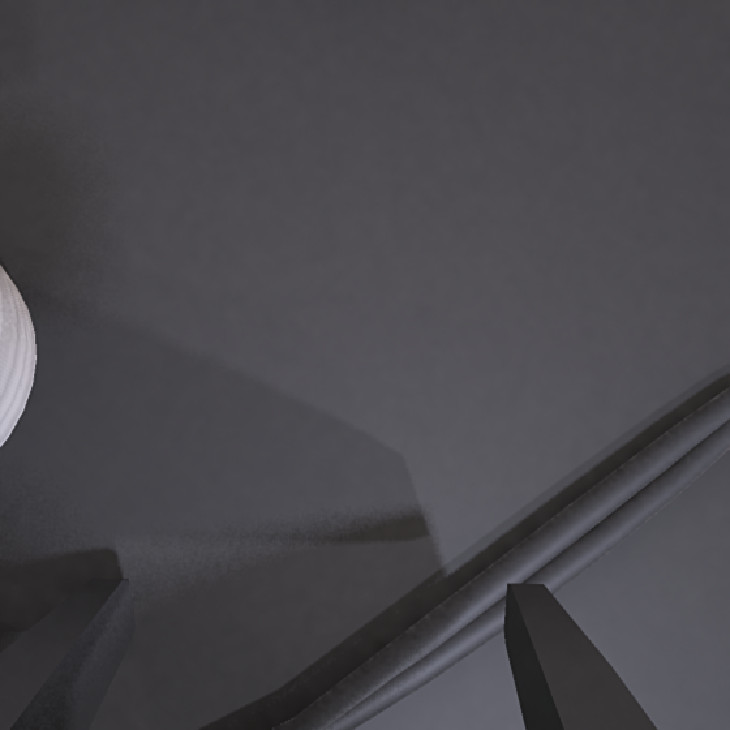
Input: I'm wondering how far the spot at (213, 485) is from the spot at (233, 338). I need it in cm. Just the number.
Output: 2.9
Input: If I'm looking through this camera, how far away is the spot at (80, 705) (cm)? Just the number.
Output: 7.7
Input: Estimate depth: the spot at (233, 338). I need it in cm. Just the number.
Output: 11.6
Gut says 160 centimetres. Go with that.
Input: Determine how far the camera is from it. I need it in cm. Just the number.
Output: 11.6
